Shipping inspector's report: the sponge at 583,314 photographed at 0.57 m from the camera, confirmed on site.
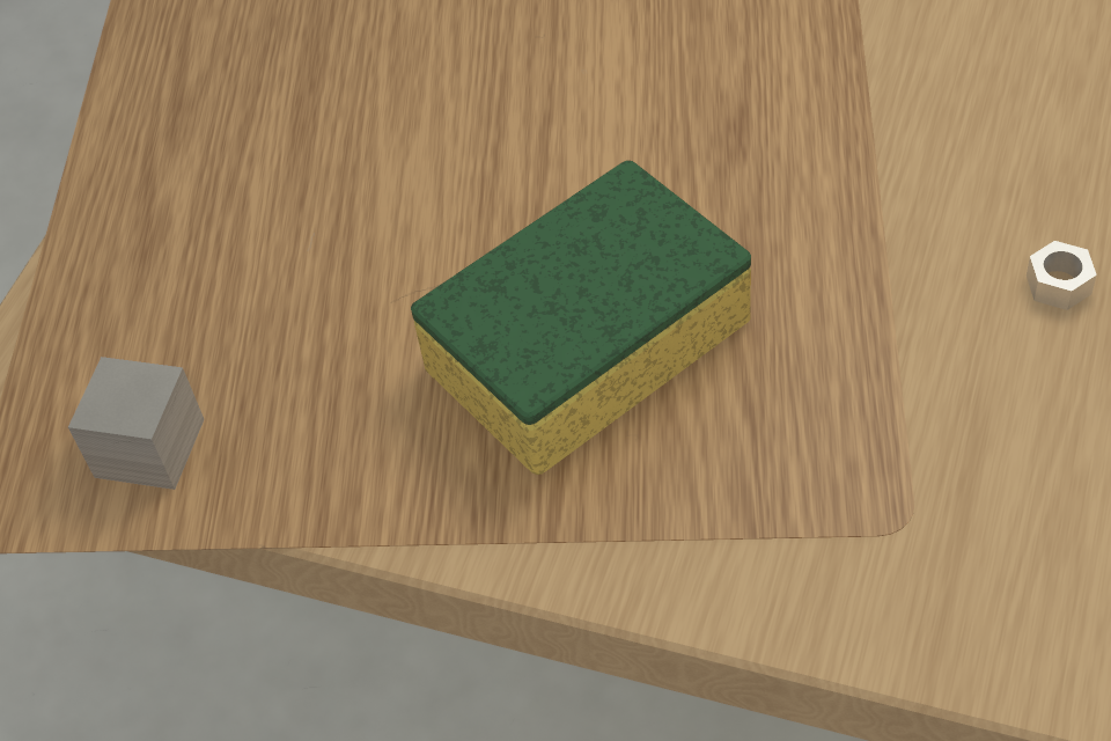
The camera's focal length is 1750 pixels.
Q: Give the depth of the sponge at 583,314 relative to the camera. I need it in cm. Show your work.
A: Distance = 57.0 cm (your figure)
Answer: 57.0 cm
